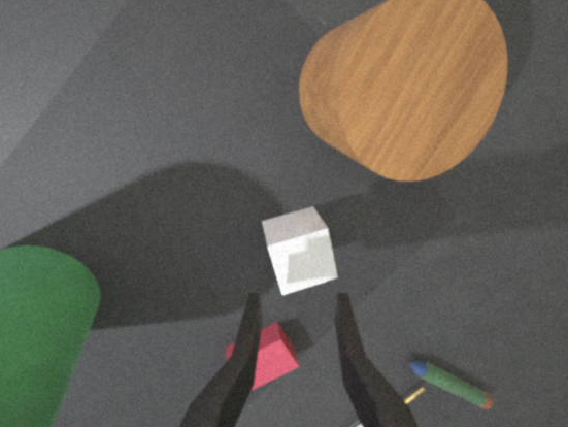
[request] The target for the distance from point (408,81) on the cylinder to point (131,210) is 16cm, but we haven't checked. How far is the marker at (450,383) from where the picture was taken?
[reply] I'd say 25cm.
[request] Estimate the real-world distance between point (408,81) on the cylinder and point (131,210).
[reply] Somewhere around 14cm.
